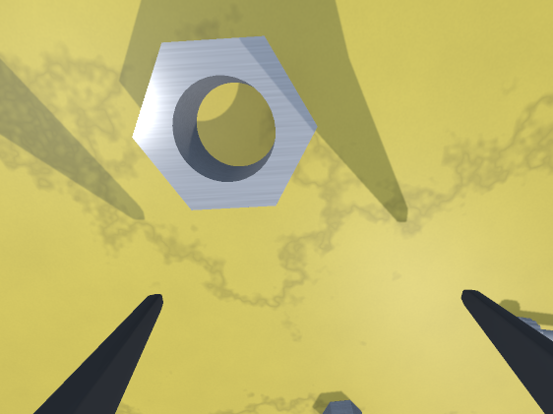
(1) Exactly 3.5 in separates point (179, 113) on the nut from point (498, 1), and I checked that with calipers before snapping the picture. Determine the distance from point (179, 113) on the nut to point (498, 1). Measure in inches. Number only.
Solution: 3.5
